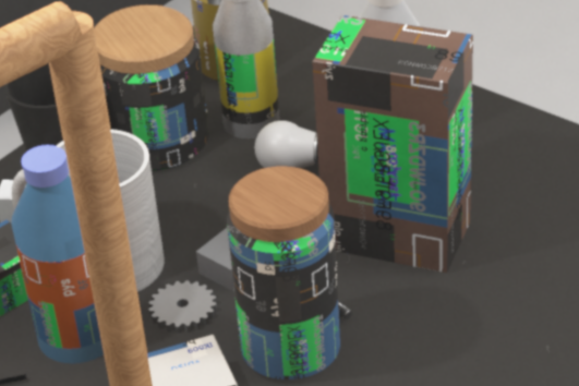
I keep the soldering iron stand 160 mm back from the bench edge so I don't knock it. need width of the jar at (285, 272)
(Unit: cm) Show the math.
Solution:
Depth: about 108.3 cm
Edge pixels: (233, 275), (336, 270)
Size in pixels = sqrt((336 - 233)^2 + (275 - 270)^2) = 103 px
Focal length: about 1600 px
Real size = depth * size in pixels / focal length = 108.3 * 103 / 1600 = 7.0 cm
